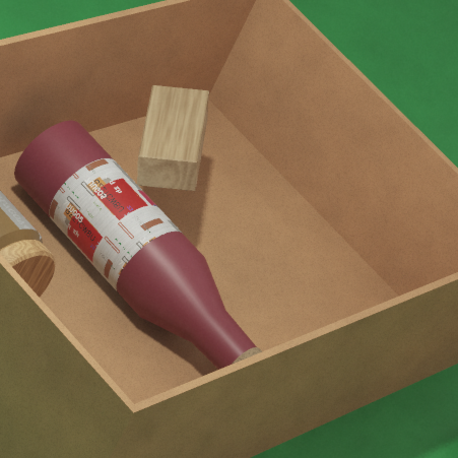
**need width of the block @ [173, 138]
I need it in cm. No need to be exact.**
approximately 4 cm

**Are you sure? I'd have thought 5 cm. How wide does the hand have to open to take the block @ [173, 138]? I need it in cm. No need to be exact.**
approximately 4 cm

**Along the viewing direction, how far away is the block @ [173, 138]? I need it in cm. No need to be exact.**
approximately 162 cm

